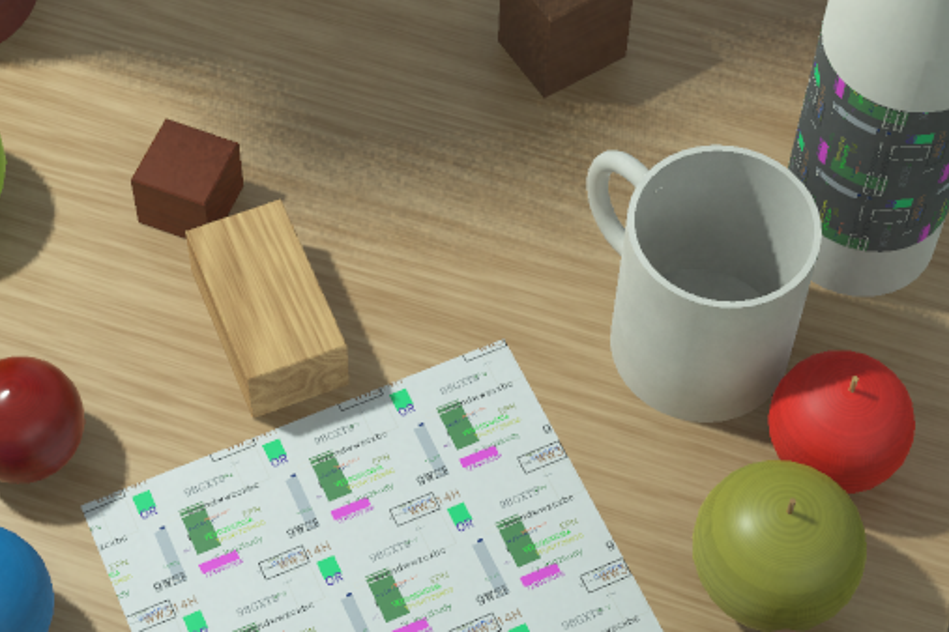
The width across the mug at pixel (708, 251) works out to 9 centimeters.
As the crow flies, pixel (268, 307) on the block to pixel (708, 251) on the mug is 21 centimeters.
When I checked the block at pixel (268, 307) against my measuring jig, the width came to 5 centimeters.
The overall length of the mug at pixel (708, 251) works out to 13 centimeters.
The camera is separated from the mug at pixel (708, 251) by 104 centimeters.
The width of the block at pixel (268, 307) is 5 centimeters.
